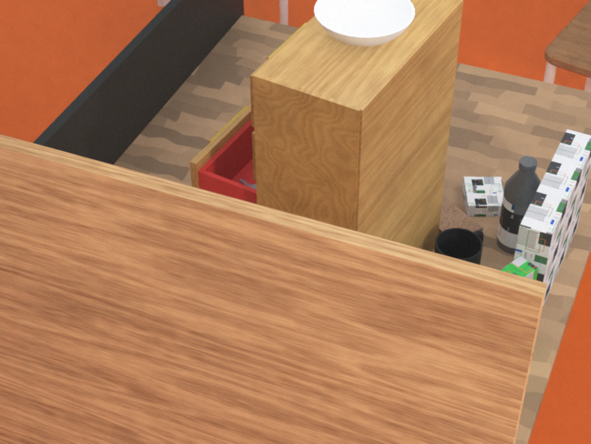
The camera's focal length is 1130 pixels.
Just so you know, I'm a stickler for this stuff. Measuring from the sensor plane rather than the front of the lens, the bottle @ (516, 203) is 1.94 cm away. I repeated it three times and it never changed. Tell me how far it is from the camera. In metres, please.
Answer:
That 1.94 cm doesn't fit this picture. I'd estimate 1.94 metres.
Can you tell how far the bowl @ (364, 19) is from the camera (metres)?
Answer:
1.65 metres.
